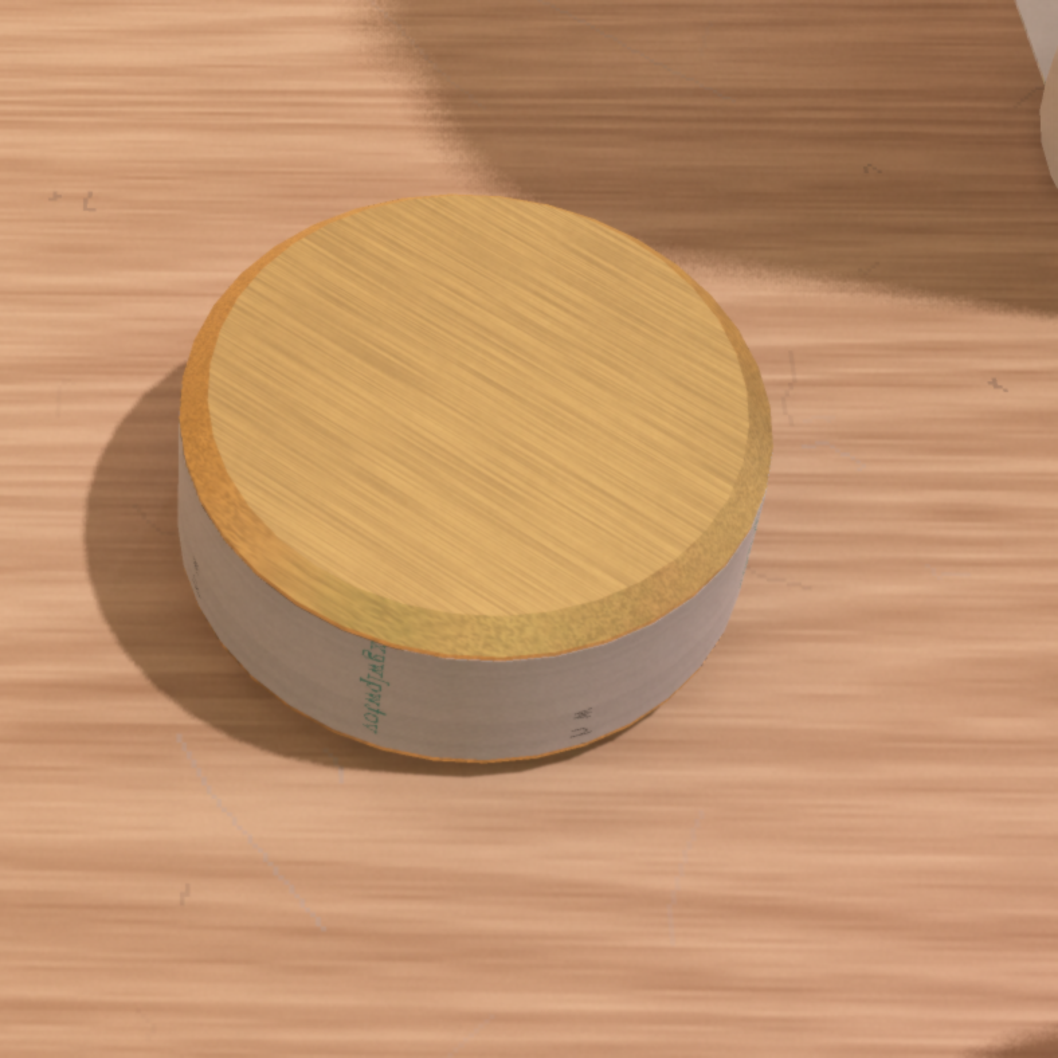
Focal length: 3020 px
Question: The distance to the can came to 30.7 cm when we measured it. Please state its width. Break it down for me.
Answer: Depth = 30.7 cm (as stated)
Opposite edges: (179, 478), (767, 478)
Apparent size = 767 - 179 = 588 px
Actual size = depth * apparent size / focal length = 30.7 * 588 / 3020 = 6.0 cm
